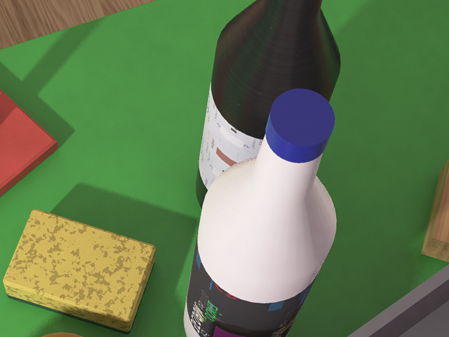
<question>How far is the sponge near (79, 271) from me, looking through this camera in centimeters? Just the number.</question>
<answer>70.3</answer>
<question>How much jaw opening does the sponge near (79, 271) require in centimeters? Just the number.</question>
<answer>6.4</answer>
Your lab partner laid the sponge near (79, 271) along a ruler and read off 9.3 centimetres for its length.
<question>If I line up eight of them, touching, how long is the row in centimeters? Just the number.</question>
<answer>74.4</answer>
